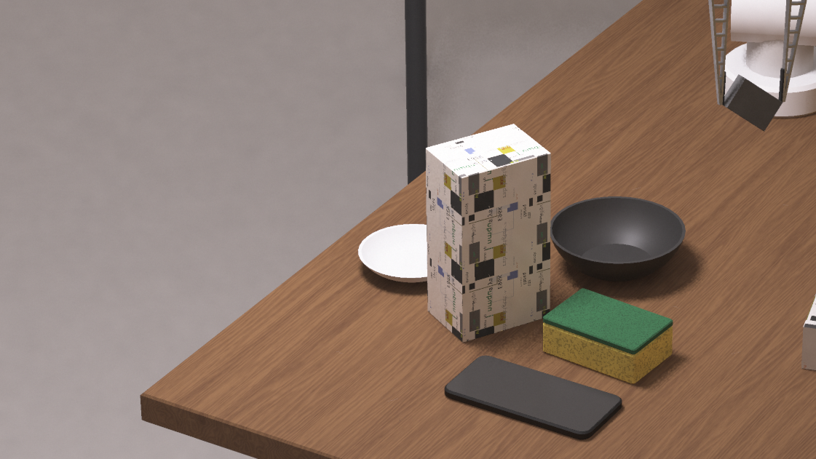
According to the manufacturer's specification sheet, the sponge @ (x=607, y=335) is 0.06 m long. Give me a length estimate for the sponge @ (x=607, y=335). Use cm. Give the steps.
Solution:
Physical span ≈ 6.0 cm, as given
There's nothing to calculate: the length is 6.0 cm.
